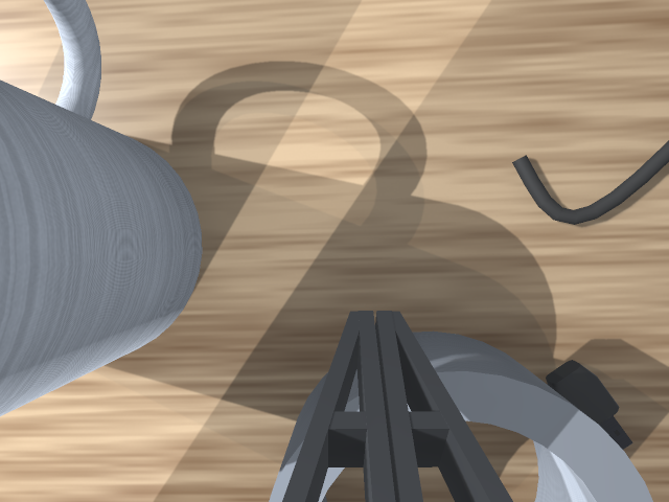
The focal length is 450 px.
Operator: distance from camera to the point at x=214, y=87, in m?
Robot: 0.161 m.
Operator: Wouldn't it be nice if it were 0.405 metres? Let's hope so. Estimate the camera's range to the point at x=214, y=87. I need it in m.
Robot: 0.161 m.
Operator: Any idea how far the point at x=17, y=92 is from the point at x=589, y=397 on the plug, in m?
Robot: 0.178 m.
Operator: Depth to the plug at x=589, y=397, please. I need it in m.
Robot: 0.145 m.
